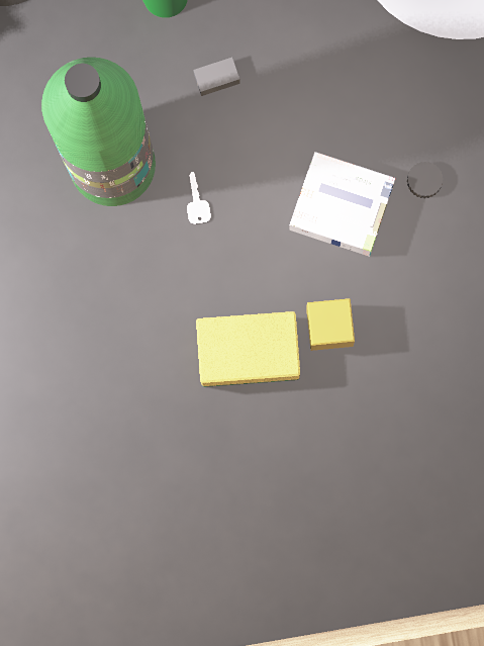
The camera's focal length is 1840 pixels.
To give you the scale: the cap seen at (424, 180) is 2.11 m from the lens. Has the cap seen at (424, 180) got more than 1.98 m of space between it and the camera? Yes
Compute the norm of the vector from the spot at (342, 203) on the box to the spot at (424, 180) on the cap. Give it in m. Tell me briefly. Straight line: 0.1 m.
